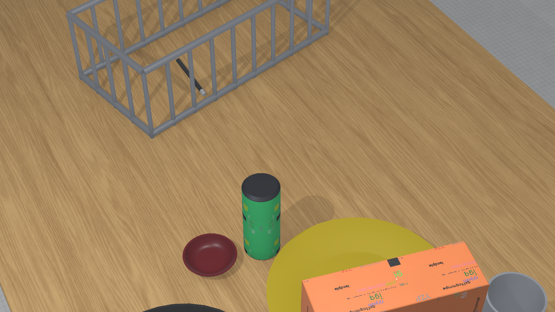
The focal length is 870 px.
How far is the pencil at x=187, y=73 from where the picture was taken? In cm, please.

154.4

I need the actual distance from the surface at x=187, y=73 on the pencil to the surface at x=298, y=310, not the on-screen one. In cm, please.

53.8

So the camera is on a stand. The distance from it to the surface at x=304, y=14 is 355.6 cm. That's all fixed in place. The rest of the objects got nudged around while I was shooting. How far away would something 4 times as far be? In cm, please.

1422.4

